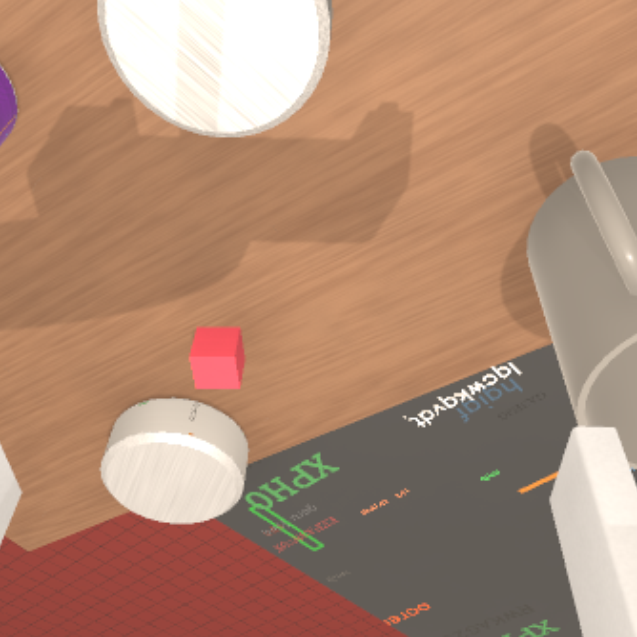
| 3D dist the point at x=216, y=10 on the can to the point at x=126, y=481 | 11 inches |
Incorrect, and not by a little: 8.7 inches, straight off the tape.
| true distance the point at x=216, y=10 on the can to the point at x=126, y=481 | 8.7 inches |
